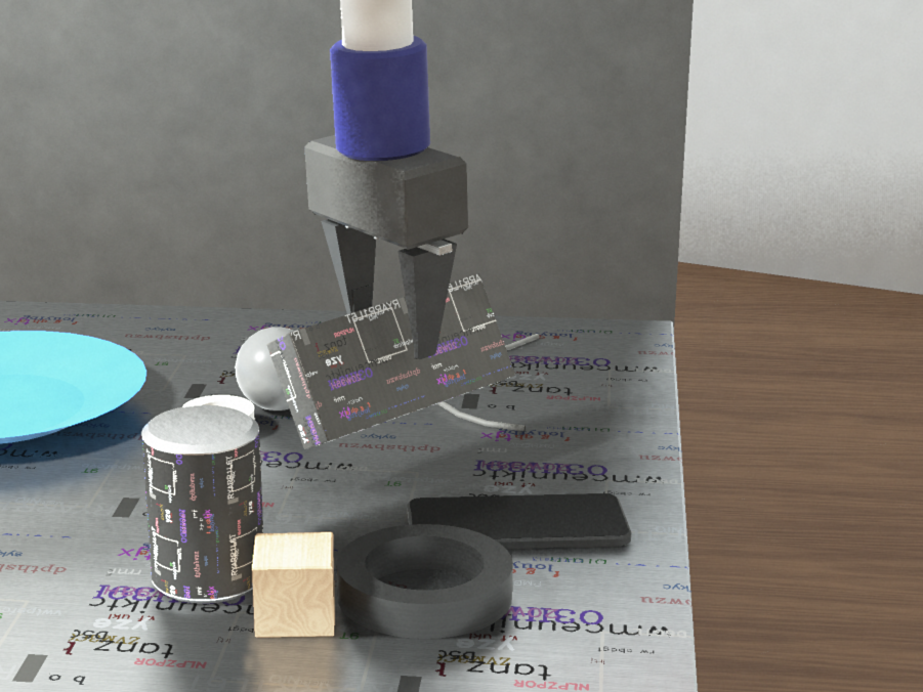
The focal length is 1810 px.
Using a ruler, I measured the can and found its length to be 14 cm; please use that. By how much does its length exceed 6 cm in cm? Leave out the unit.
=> 8
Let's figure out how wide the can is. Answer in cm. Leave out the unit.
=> 8
